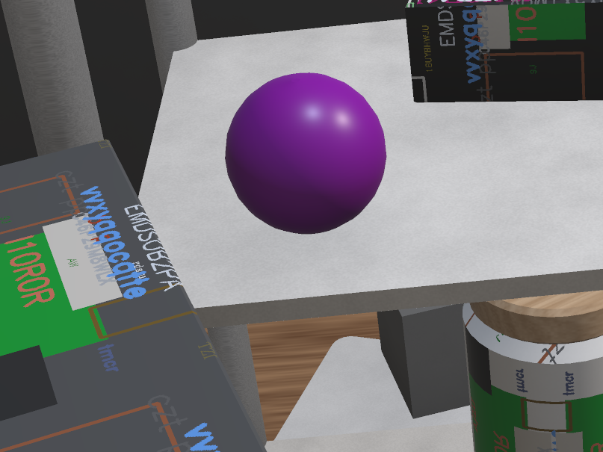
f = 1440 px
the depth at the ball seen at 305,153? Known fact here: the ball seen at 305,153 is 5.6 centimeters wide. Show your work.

Actual size = 5.6 cm, as given
Edge pixels: (226, 153), (385, 153)
Size in pixels = 385 − 226 = 159 px
Depth = focal length × actual size / size in pixels = 1440 × 5.6 / 159 = 50.7 cm
